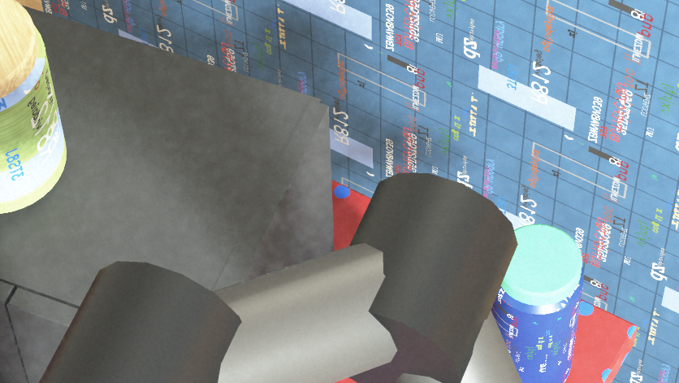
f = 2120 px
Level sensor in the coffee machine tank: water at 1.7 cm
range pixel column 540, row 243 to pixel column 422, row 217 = 38.2 cm
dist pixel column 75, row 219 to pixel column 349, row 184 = 79.9 cm
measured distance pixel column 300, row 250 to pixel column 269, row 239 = 9 cm
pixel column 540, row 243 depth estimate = 140.3 cm
